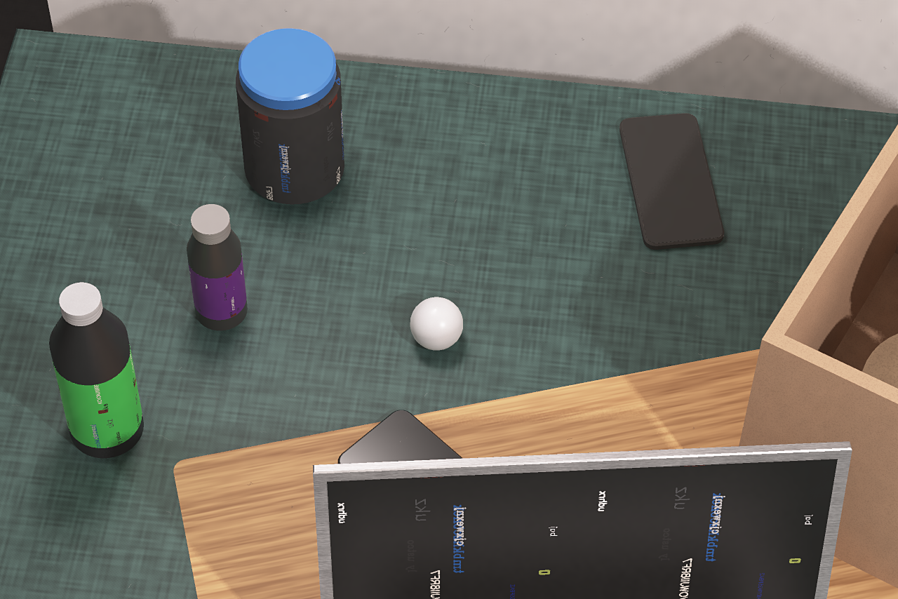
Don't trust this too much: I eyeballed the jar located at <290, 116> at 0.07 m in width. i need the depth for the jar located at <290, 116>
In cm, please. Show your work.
Real size ~ 8.4 cm
Opposite edges: (239, 118), (341, 114)
Size in pixels = sqrt((341 - 239)**2 + (118 - 114)**2) = 102 px
Focal length ~ 2230 px
Distance from the camera = focal length * real size / size in pixels = 2230 * 8.4 / 102 = 183.6 cm
